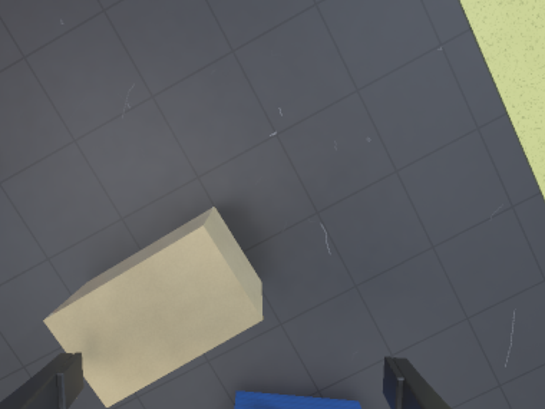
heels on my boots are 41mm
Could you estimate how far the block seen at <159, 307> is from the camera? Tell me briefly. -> 159mm or so.
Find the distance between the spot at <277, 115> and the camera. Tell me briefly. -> Around 191mm.
